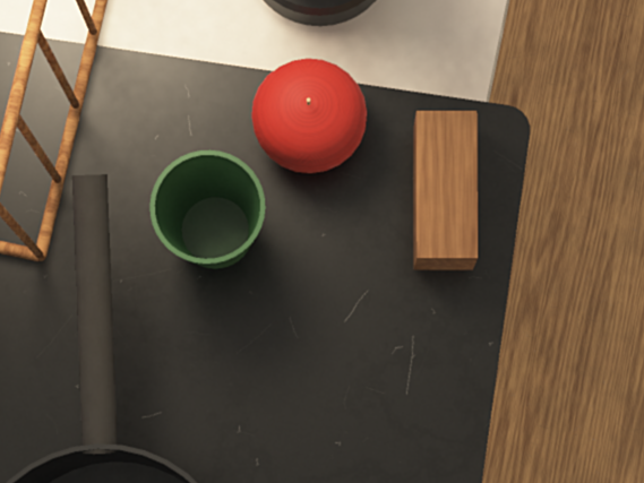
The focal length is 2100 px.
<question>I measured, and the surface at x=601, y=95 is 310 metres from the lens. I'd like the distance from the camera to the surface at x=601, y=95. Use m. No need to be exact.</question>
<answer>Roughly 2.1 metres. The 310 metres figure must have the wrong number or unit.</answer>
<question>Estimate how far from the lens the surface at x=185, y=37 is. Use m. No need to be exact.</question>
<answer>1.4 metres</answer>
